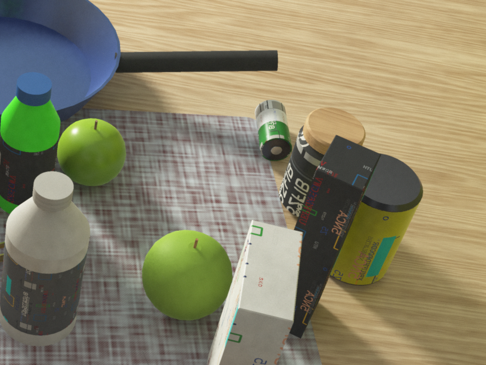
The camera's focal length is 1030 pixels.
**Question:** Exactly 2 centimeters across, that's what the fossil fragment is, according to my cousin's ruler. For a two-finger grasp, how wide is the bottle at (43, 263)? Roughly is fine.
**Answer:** 6 centimeters

